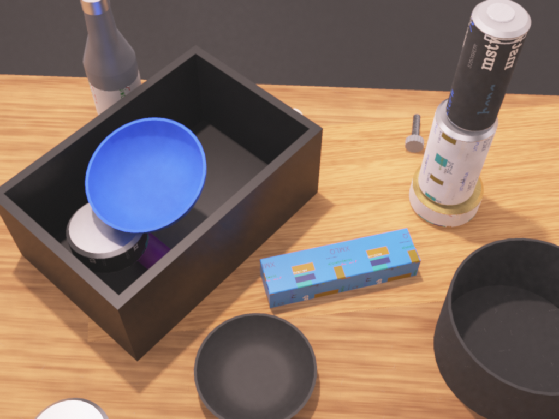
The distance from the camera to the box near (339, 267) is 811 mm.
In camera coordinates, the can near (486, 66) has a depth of 685 mm.
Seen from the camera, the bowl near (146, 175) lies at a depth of 820 mm.
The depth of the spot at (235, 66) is 2025 mm.
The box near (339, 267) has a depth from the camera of 811 mm.
